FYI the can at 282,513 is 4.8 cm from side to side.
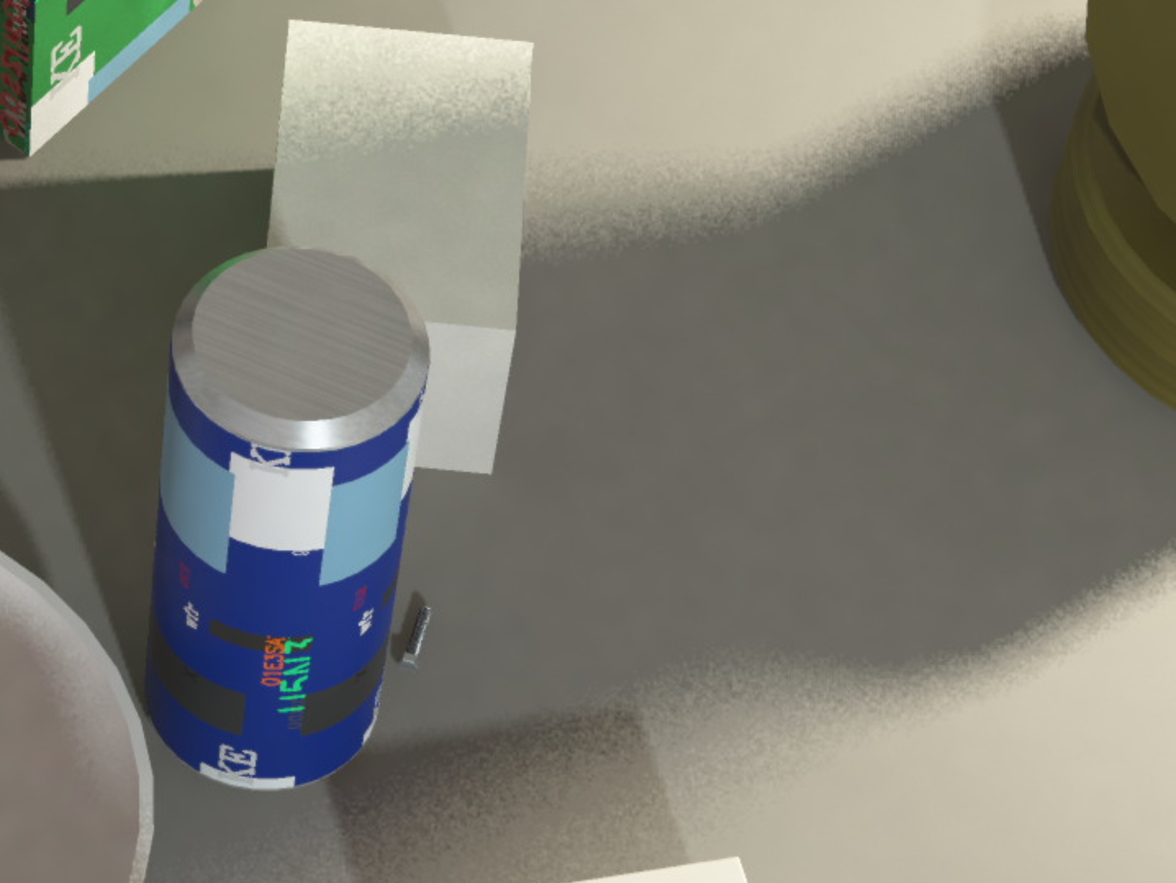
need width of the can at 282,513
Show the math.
True size ≈ 4.8 cm (given)
No estimate is needed, so the answer is 4.8 cm.
